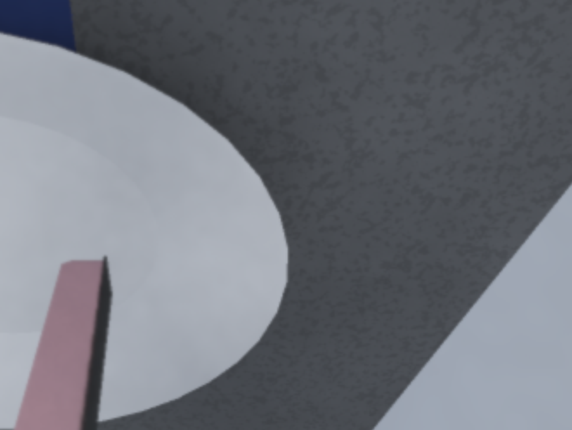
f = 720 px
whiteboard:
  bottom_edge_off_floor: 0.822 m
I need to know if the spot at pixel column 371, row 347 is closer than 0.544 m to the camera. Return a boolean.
True
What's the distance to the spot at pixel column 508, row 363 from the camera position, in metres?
1.904 m.
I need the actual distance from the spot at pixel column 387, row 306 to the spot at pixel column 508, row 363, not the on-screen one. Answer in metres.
1.694 m.
